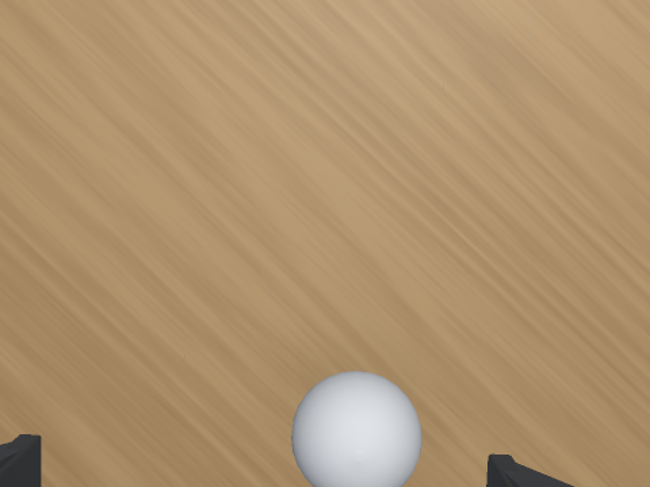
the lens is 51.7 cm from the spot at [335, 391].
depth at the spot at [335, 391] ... 51.7 cm
